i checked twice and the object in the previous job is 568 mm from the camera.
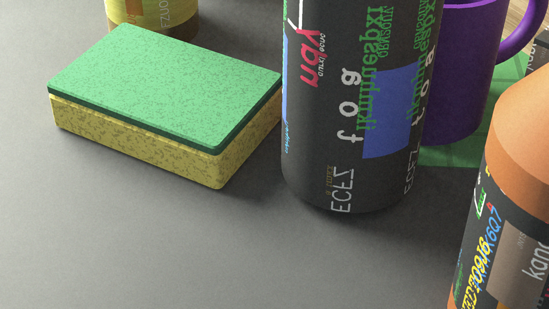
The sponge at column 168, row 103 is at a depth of 386 mm.
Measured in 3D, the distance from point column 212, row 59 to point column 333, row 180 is 103 mm.
